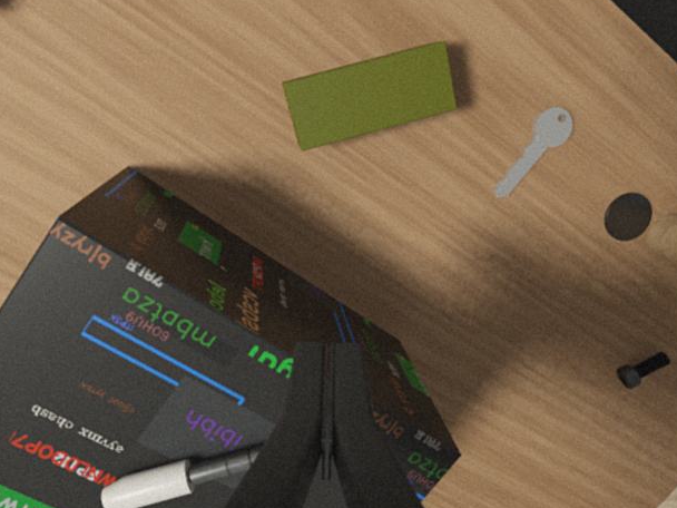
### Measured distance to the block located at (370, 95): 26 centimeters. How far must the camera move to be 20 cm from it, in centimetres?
6 cm.

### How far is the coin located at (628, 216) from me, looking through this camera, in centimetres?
32.5 cm.

